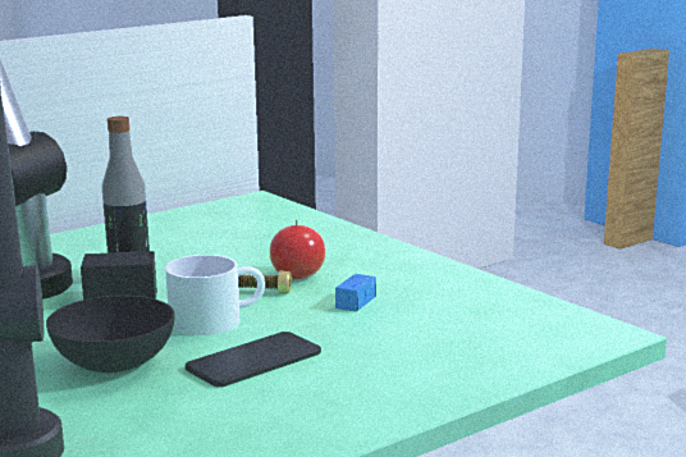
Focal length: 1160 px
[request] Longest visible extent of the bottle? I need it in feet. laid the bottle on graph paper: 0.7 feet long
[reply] 0.7
